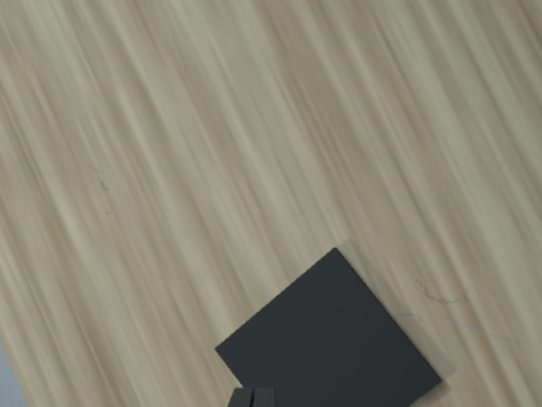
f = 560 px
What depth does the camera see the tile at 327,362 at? 19.2 cm
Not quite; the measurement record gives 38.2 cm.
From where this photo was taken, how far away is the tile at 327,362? 38.2 cm
